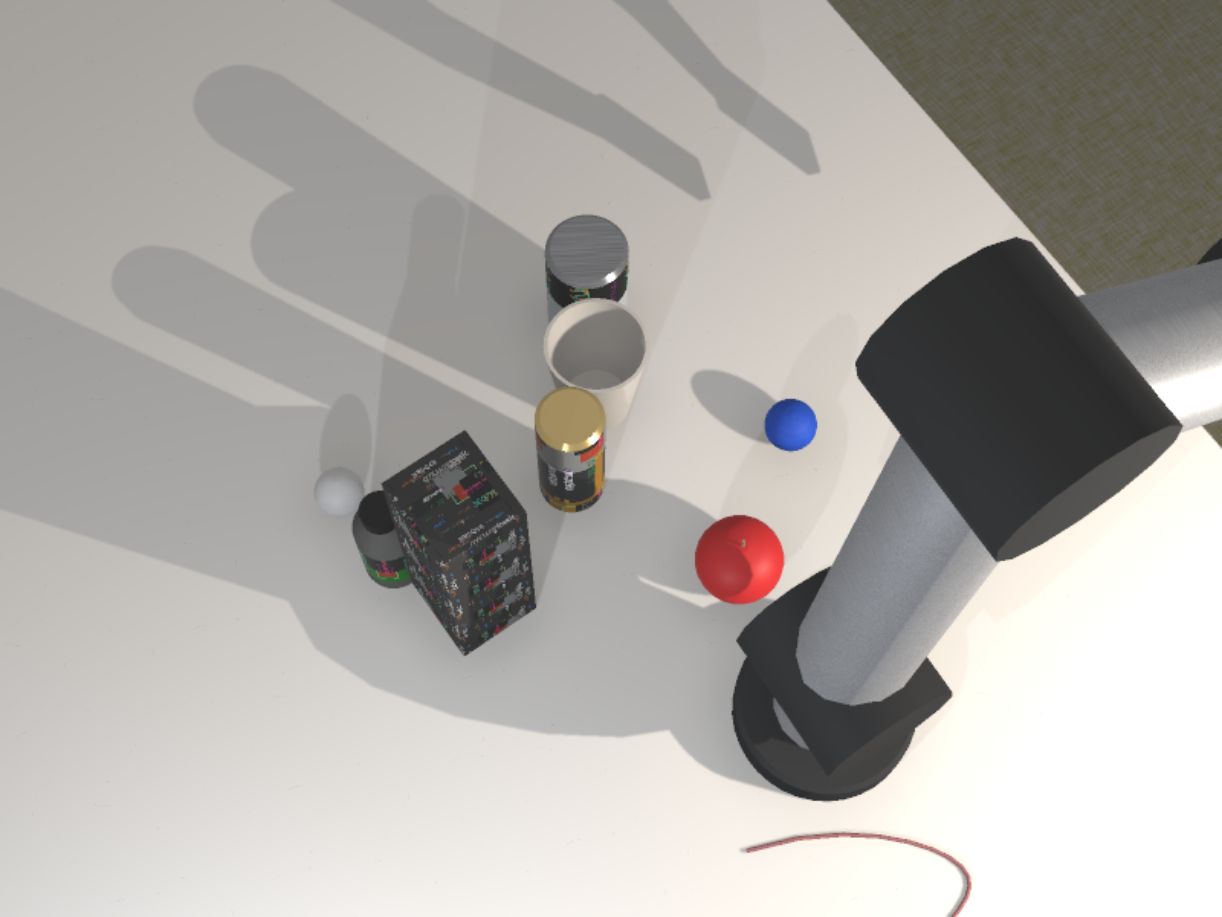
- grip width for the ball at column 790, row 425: 42 millimeters
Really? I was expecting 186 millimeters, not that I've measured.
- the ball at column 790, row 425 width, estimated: 42 millimeters
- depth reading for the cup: 1381 millimeters
